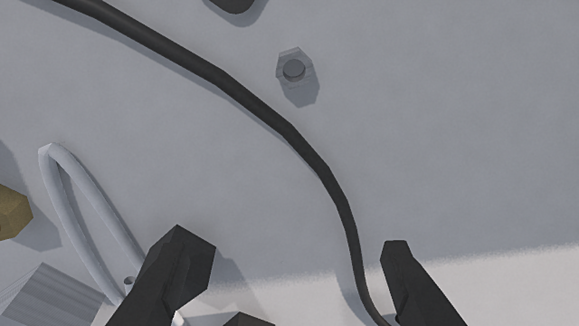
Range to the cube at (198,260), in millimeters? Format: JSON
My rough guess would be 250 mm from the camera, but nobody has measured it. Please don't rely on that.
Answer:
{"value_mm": 157}
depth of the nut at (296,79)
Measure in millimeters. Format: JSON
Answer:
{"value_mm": 115}
